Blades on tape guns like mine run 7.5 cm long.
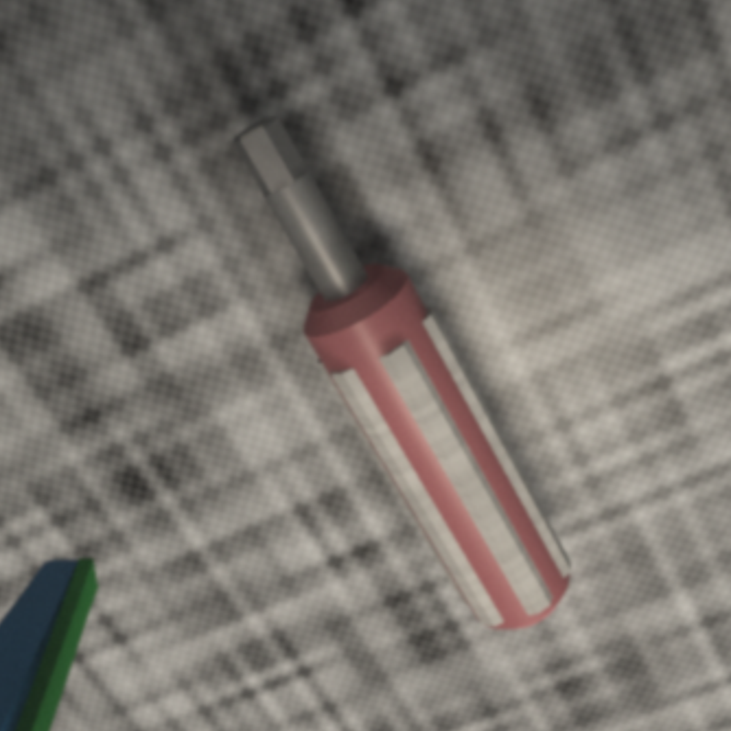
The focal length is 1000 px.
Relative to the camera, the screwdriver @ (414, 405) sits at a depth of 16.6 cm.
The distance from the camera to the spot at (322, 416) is 19.2 cm.
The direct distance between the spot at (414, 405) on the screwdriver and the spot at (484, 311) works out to 2.6 cm.
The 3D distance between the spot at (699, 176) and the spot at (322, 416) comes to 8 cm.
